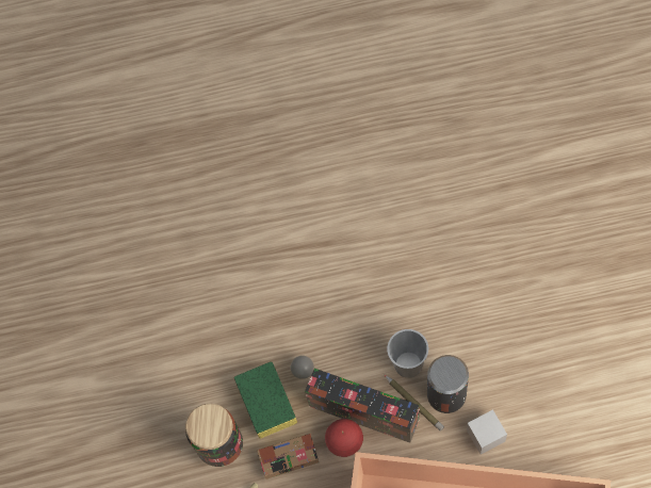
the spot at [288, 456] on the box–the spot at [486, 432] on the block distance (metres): 0.33
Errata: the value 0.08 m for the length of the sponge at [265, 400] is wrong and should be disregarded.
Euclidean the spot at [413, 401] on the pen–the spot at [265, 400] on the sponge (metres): 0.25
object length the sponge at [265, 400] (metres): 0.11
